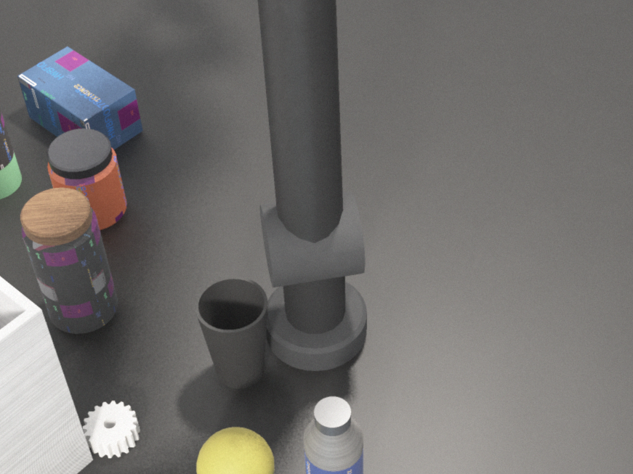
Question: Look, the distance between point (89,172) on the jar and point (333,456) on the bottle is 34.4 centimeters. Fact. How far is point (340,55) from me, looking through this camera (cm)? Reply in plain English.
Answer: It's 112.3 centimeters away.

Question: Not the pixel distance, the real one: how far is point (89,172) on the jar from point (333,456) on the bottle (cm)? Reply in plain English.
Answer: It comes to 34.4 centimeters.

